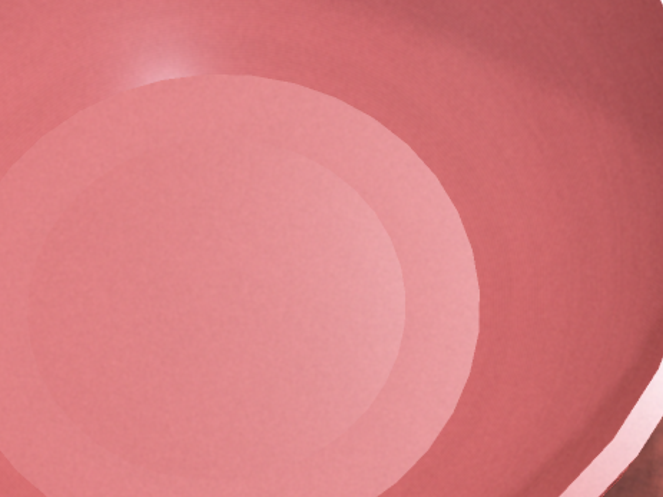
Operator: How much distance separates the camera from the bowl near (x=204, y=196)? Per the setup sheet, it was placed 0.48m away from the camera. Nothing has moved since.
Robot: 0.48m.
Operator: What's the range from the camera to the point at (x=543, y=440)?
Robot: Around 0.454m.
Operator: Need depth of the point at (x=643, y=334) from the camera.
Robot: Around 0.449m.
